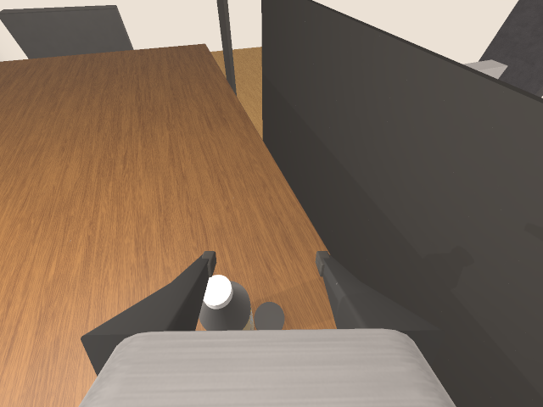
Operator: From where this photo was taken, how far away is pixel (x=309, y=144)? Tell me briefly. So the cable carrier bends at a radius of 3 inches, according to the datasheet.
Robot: Approximately 45.8 inches.
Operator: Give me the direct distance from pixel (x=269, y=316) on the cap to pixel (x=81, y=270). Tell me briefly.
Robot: ~14.6 inches
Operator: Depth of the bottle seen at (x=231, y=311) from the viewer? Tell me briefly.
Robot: Roughly 9.4 inches.
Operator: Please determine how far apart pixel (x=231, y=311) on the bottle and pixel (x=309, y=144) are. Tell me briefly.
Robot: About 41.1 inches.
